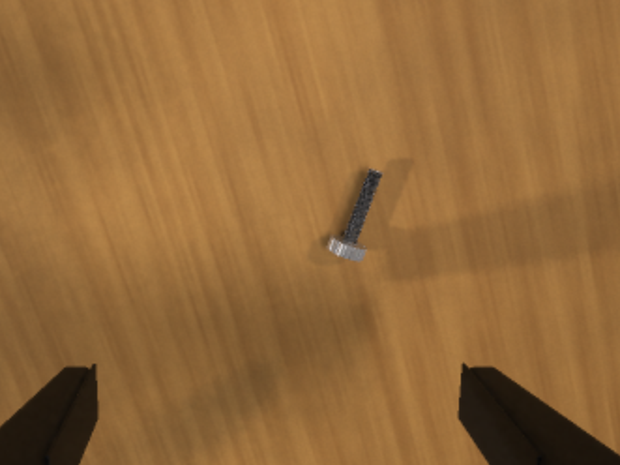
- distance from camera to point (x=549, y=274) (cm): 22.5
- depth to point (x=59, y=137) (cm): 18.9
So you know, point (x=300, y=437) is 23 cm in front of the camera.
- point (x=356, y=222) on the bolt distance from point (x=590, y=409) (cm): 11.4
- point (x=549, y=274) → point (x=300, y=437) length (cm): 10.2
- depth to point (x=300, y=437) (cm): 23
